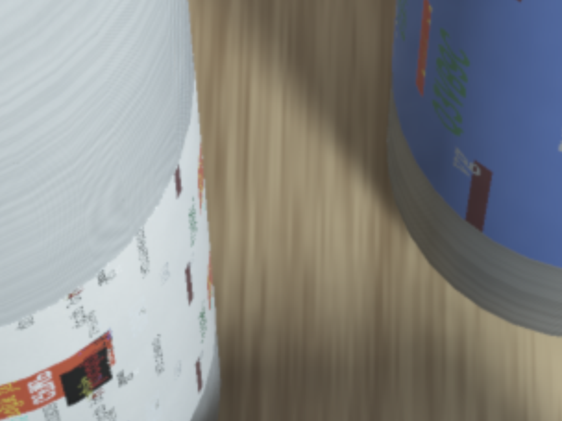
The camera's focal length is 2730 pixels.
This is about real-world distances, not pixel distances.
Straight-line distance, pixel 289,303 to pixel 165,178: 6 inches.
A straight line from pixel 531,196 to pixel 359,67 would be 4 inches long.
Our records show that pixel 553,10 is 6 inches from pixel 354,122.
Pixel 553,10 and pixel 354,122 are 6 inches apart.
